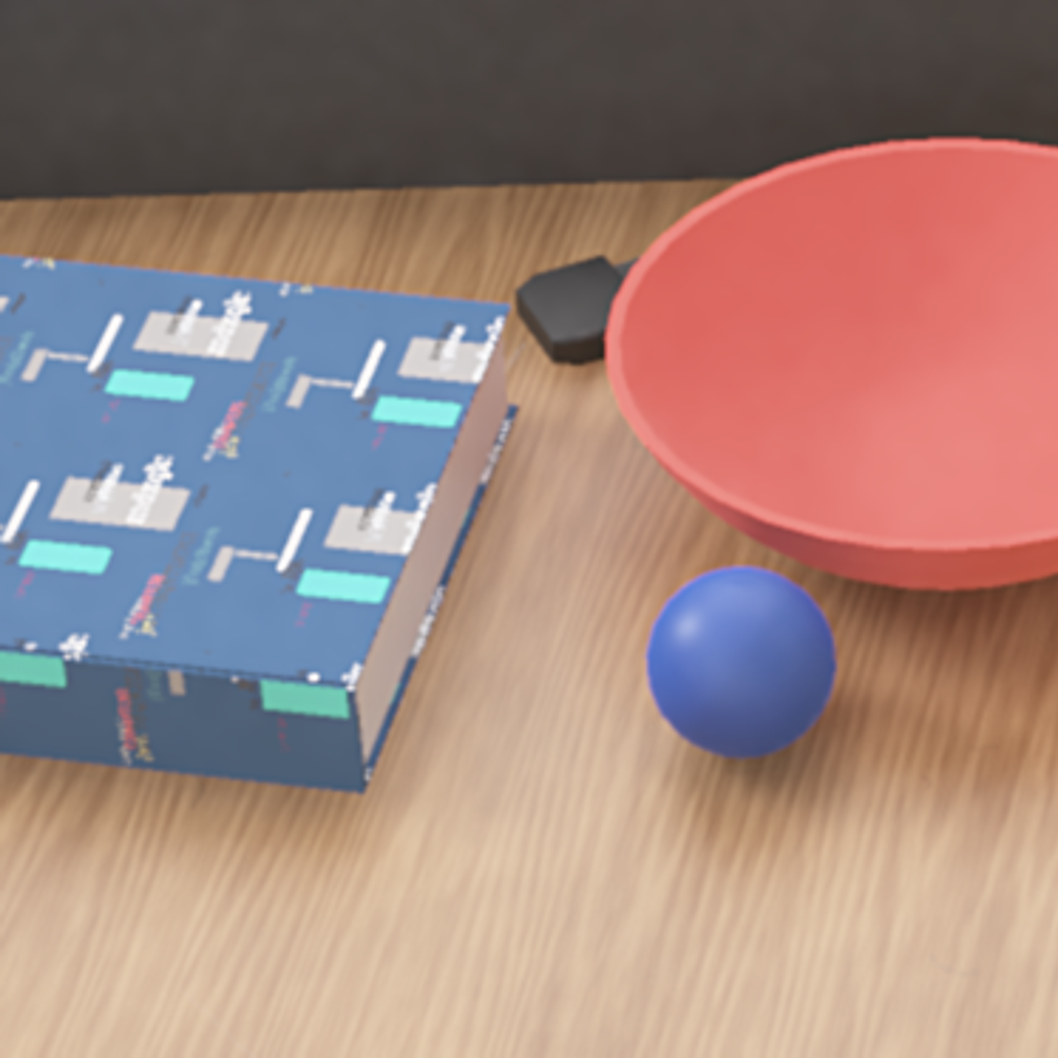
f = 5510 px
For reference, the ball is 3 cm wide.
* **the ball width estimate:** 3 cm
